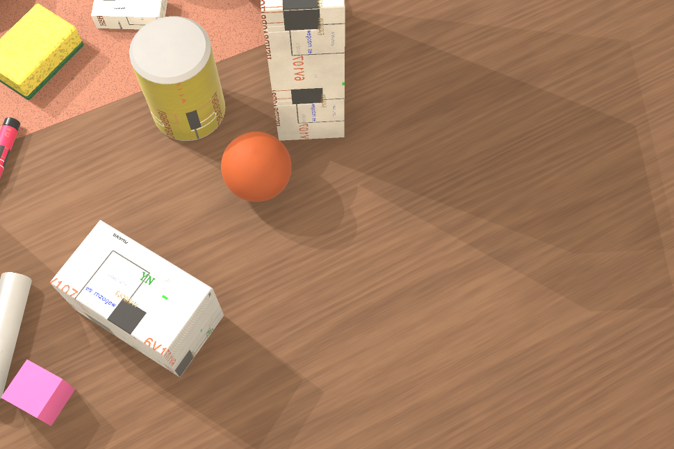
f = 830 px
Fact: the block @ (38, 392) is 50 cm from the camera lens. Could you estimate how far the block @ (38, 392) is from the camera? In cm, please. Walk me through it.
Depth = 50.0 cm (as stated)
There's nothing to calculate: the depth is 50.0 cm.
